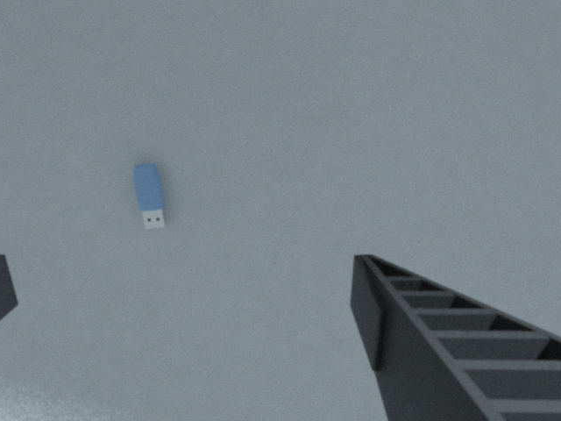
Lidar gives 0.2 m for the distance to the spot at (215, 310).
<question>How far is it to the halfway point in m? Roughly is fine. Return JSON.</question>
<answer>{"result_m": 0.1}</answer>
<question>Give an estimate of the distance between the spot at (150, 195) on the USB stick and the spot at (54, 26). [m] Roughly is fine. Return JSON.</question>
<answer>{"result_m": 0.08}</answer>
